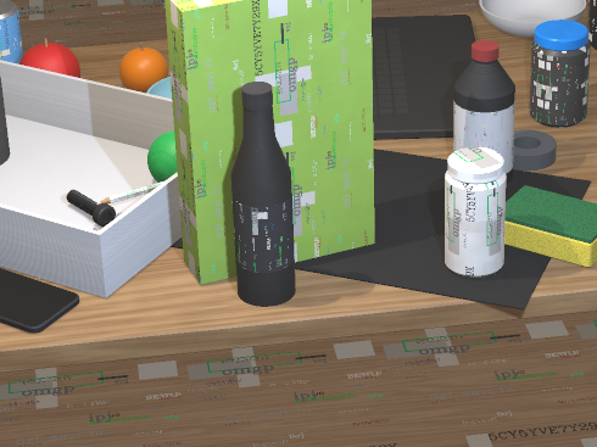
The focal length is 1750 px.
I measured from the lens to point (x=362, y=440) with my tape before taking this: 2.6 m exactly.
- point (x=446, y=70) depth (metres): 1.86
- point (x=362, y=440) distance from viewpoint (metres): 2.6
